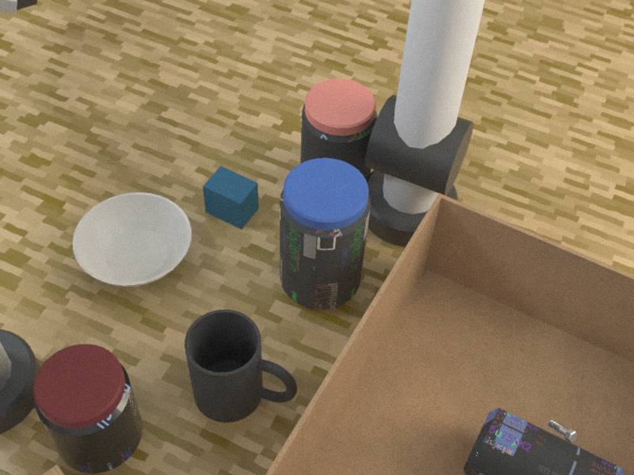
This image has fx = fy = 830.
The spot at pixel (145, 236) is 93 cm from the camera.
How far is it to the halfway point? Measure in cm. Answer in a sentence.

That comes to 46.5 cm.

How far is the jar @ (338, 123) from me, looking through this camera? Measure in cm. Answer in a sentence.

The depth is 87.8 cm.

